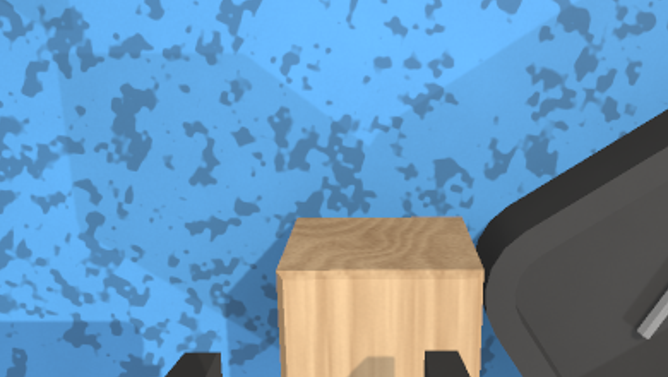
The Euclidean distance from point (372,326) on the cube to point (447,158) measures 0.054 m.
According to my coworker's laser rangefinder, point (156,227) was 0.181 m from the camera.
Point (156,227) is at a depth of 0.181 m.
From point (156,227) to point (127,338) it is 0.032 m.
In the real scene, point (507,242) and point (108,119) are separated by 0.098 m, point to point.
